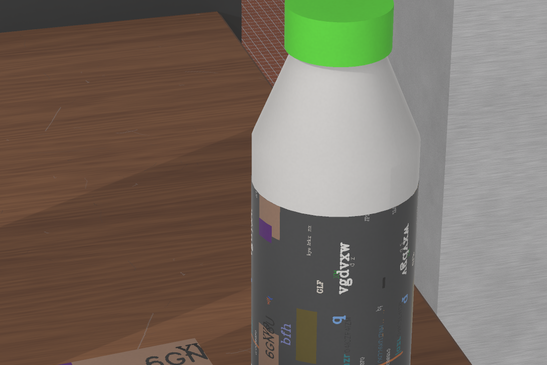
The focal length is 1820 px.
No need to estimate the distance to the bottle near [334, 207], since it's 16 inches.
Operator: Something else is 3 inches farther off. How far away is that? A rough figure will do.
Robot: 19 inches
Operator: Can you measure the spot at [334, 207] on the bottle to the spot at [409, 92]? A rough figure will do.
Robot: 36 inches
